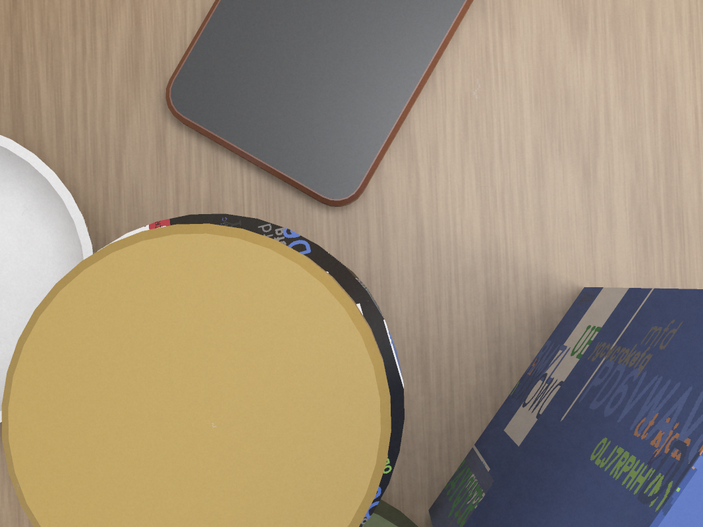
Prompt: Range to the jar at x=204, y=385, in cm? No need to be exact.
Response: Roughly 18 cm

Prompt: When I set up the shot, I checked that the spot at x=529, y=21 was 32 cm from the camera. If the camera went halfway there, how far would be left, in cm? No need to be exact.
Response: 16 cm

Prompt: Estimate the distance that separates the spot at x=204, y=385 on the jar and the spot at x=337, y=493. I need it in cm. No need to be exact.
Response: Roughly 3 cm

